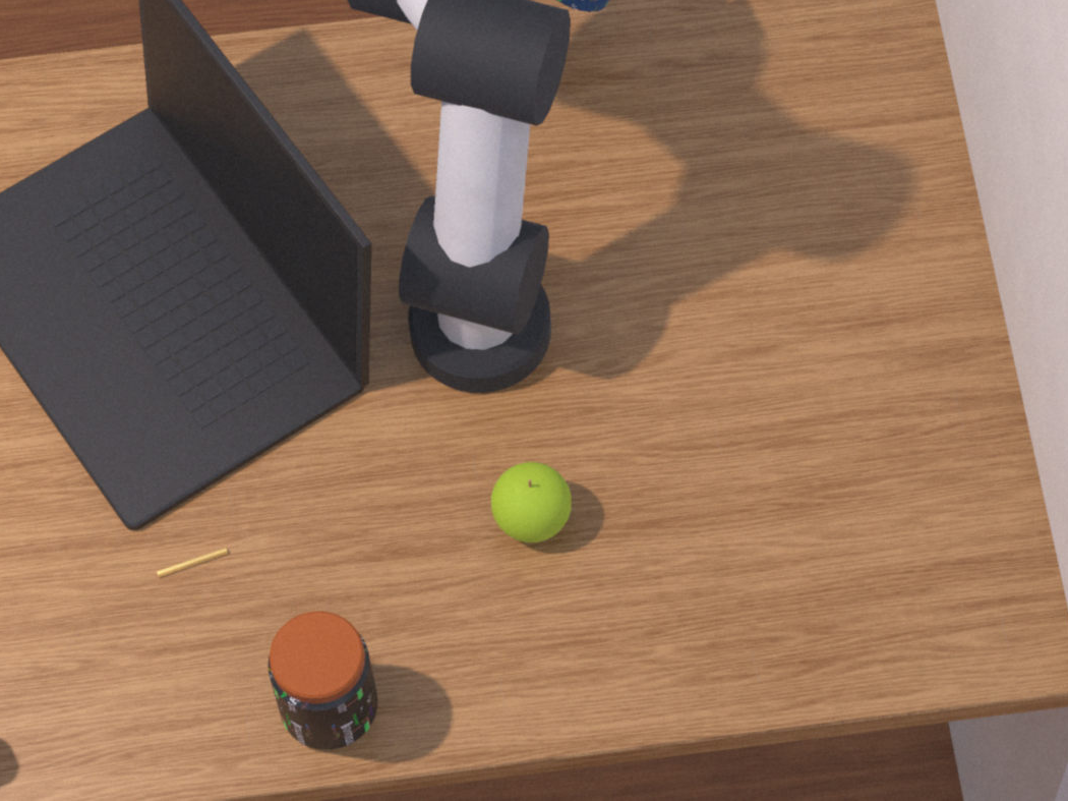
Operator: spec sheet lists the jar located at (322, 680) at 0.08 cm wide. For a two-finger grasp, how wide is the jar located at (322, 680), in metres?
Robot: About 0.08 meters, going by the photo. Is 0.08 cm a typo?
